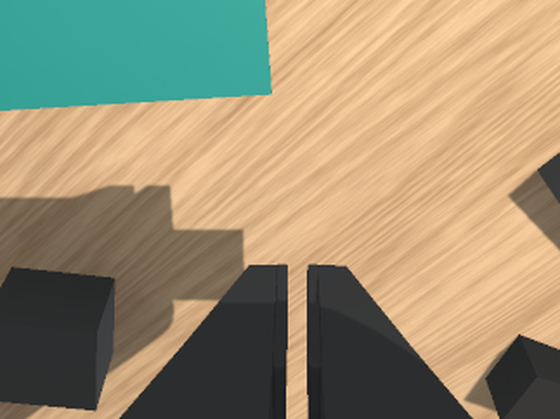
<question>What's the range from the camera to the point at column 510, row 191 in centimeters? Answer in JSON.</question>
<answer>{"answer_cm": 25.9}</answer>
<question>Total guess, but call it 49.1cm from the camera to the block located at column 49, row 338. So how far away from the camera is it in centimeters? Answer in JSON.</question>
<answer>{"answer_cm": 24.9}</answer>
